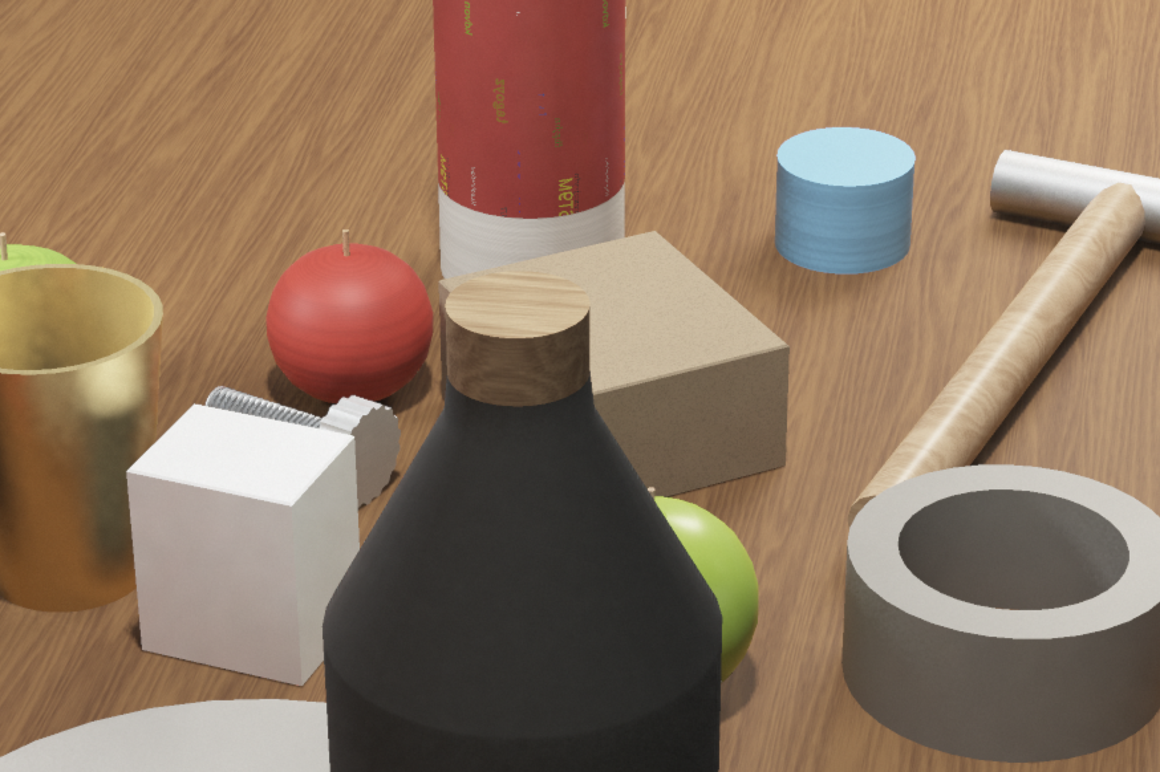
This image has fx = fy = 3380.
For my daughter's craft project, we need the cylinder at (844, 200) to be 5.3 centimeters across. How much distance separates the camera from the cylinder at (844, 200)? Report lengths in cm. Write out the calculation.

Physical span ≈ 5.5 cm
Opposite edges: (777, 198), (912, 202)
Apparent span = √((912 - 777)² + (202 - 198)²) = 135 px
Distance from the camera = focal length · physical span / apparent span = 3380 · 5.5 / 135 = 137.7 cm
